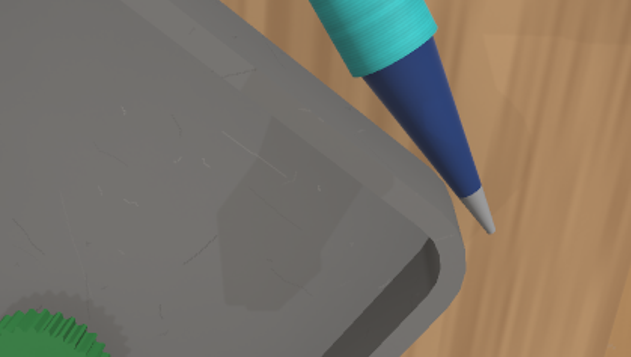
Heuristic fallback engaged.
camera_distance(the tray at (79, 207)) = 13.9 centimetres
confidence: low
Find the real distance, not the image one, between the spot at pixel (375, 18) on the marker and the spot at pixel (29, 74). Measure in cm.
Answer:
6.8 centimeters.
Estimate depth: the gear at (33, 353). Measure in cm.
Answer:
16.5 centimeters.
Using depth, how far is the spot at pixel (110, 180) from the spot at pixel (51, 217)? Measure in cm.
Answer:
1.5 centimeters.
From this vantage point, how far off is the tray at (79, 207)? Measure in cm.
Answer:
16.1 centimeters.
